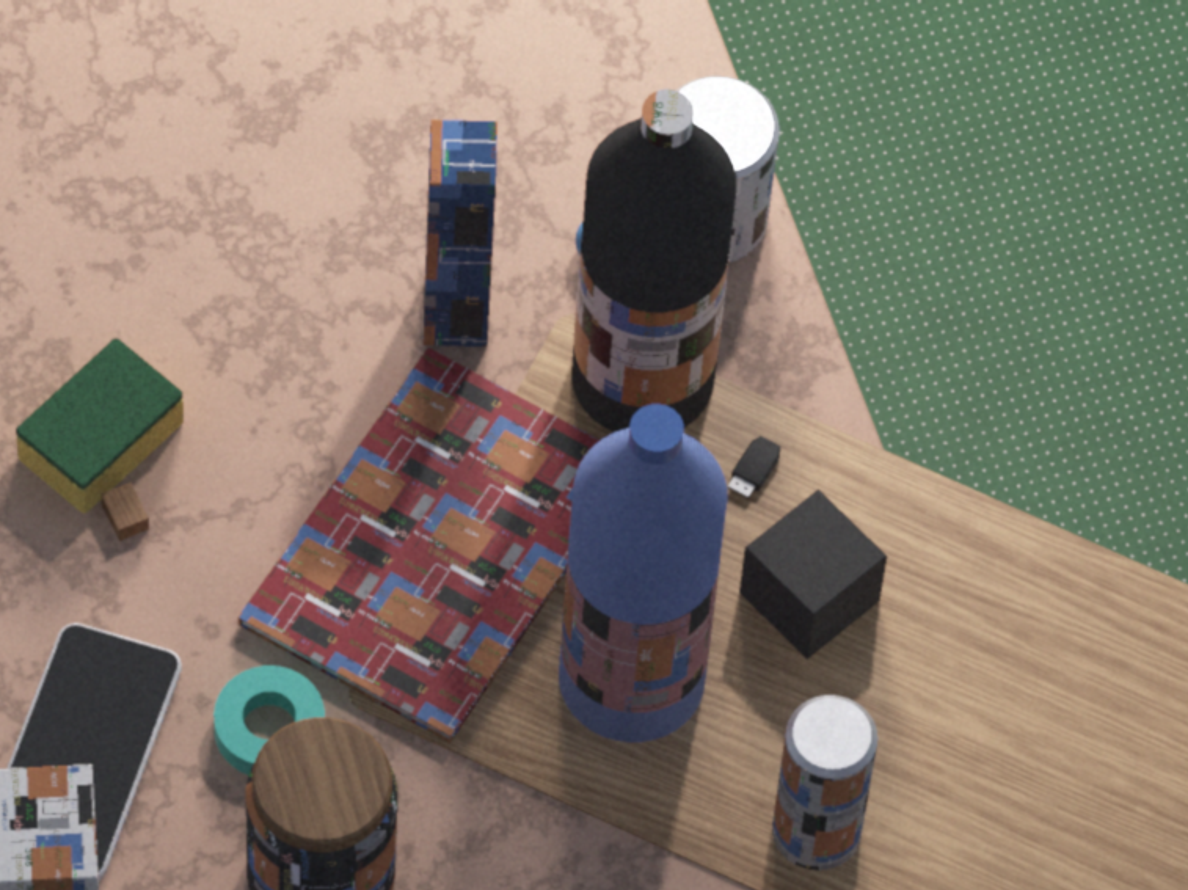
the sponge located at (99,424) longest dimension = 0.1 meters
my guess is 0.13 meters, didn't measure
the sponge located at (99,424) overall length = 0.1 meters
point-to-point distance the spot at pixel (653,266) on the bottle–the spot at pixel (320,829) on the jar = 0.39 meters
